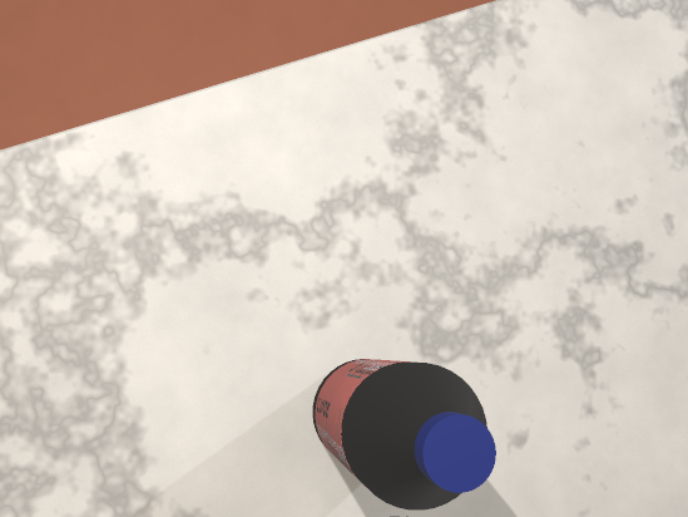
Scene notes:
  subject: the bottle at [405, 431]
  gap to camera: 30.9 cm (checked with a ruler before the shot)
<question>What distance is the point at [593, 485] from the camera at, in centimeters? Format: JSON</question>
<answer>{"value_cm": 50.1}</answer>
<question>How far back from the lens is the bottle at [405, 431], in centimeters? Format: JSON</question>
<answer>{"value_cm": 30.9}</answer>
